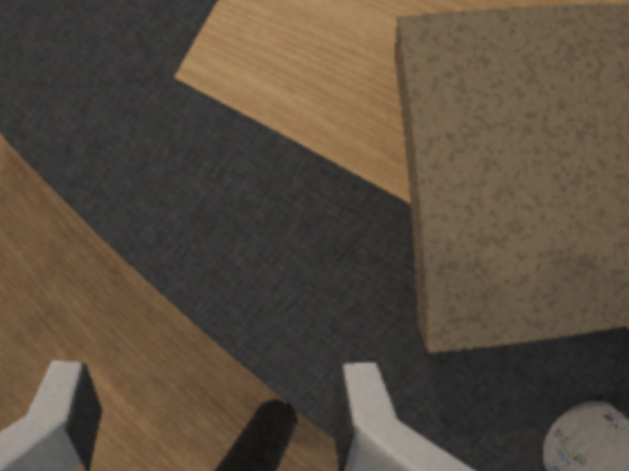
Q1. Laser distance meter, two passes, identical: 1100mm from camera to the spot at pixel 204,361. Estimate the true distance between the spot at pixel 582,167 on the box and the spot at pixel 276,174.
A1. 166mm.

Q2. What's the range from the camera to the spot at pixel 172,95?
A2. 305mm.

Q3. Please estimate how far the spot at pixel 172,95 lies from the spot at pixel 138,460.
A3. 1086mm.

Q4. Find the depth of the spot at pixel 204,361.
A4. 1100mm.

